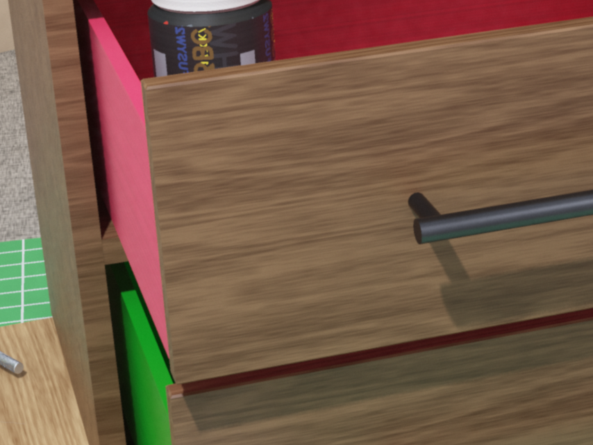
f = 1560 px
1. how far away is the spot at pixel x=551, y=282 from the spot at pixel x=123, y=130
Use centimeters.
21 cm.
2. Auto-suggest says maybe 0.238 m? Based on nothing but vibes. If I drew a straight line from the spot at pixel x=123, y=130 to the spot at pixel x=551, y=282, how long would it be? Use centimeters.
21 cm.
